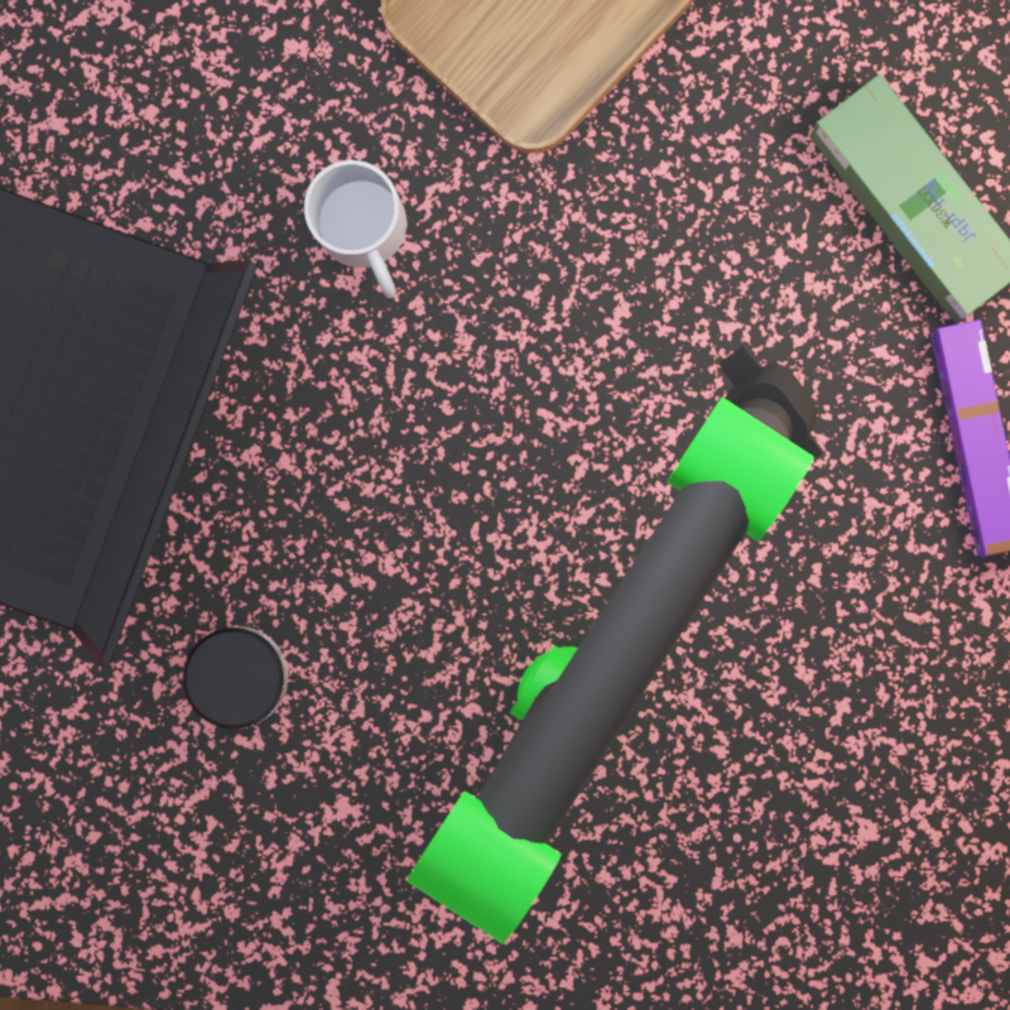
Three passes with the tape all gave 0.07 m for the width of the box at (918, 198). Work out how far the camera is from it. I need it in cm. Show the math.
Real size ≈ 7.0 cm (given)
Opposite edges: (880, 228), (955, 170)
Size in pixels = sqrt((955 - 880)^2 + (228 - 170)^2) = 95 px
Focal length ≈ 2540 px
Distance = focal length * real size / size in pixels = 2540 * 7.0 / 95 = 187.2 cm
